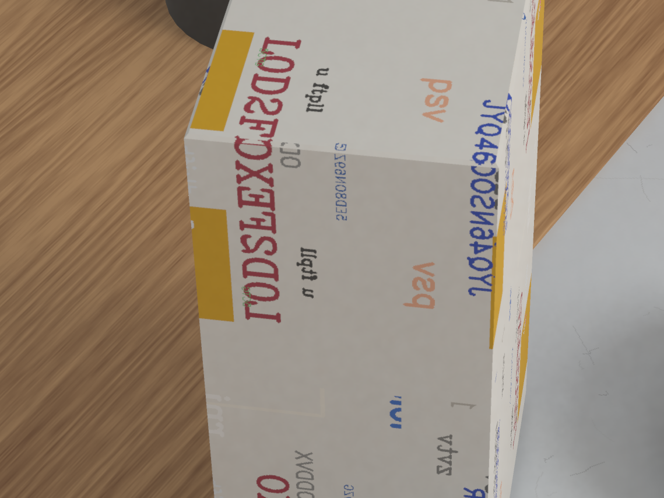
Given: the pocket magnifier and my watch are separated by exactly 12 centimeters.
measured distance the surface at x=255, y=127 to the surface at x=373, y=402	7.7 centimeters
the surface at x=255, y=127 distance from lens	48.9 centimeters
